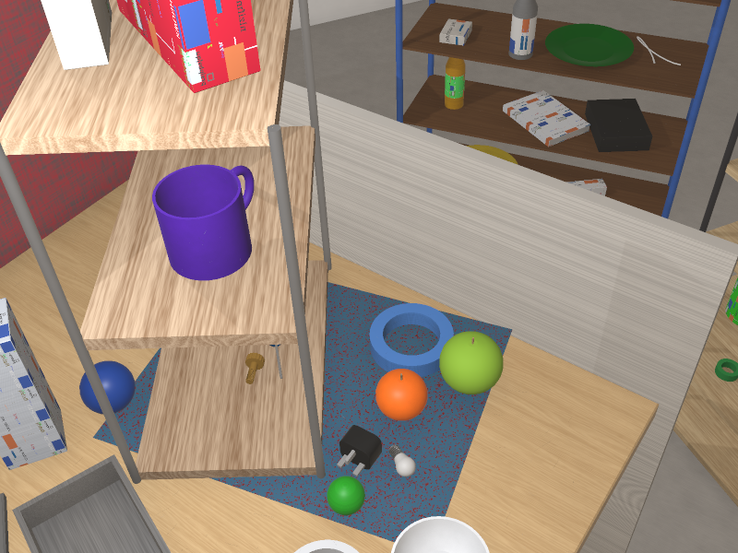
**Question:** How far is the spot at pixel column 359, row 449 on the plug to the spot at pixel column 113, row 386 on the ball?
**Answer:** 31 cm

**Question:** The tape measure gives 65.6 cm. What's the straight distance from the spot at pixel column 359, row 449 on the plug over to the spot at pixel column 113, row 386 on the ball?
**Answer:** 65.6 cm

